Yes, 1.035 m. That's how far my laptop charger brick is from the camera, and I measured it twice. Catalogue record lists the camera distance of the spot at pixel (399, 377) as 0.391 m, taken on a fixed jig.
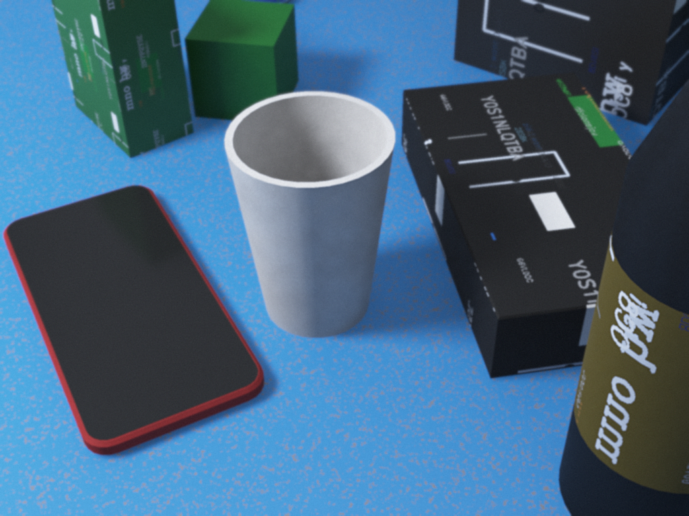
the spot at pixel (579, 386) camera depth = 0.317 m
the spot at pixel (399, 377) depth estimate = 0.391 m
